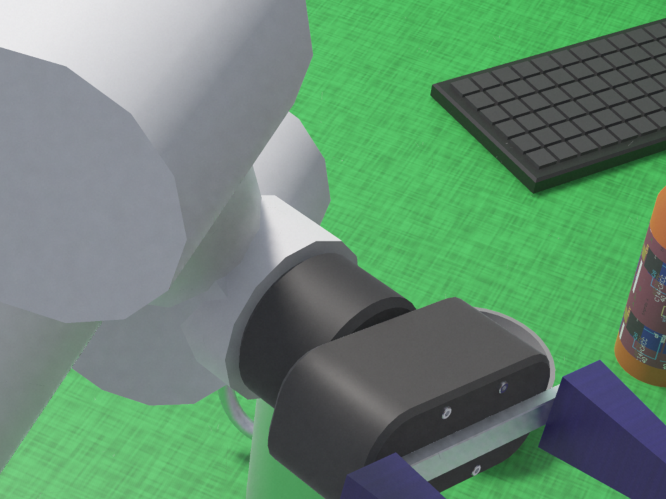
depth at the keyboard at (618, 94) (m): 1.351
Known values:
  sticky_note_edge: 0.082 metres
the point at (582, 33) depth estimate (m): 1.443
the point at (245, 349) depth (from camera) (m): 0.698
